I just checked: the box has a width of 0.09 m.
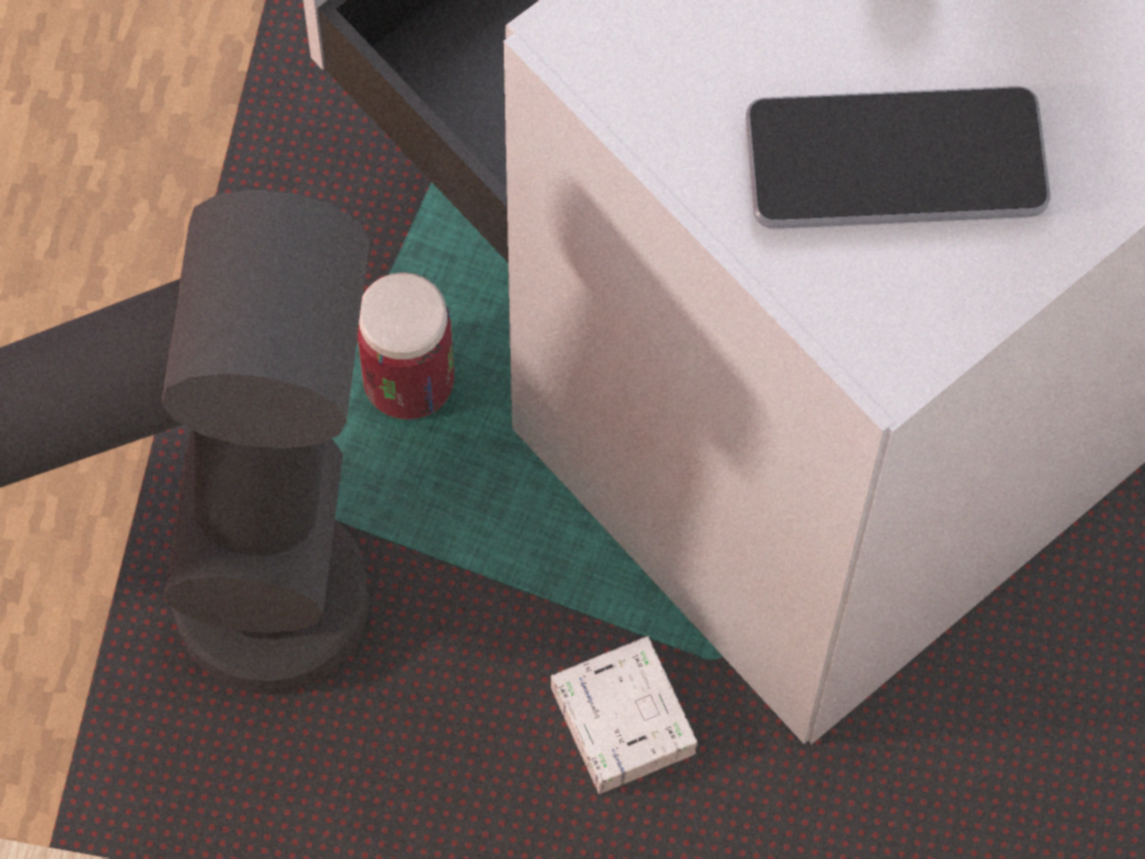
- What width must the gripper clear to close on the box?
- 0.09 m.
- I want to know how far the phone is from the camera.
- Around 2.12 m.
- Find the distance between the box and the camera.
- Around 2.65 m.
